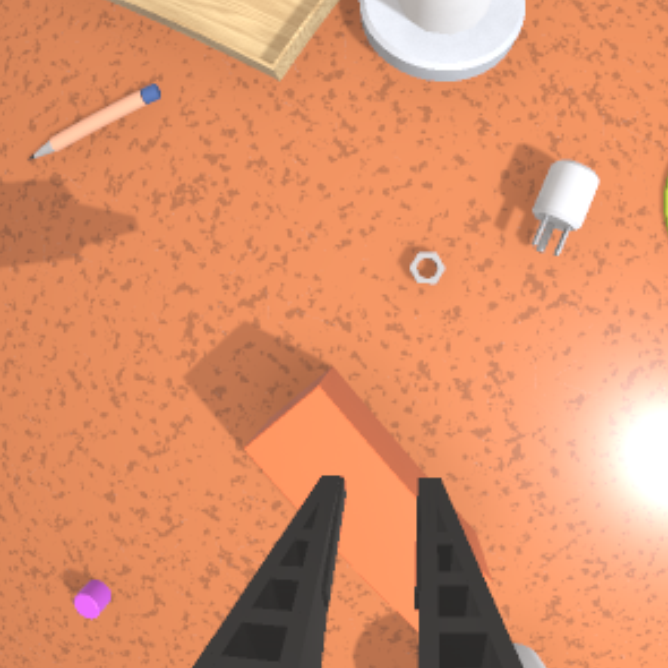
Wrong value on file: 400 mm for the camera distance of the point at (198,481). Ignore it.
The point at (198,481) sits 318 mm from the camera.
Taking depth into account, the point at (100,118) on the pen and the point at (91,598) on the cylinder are 291 mm apart.
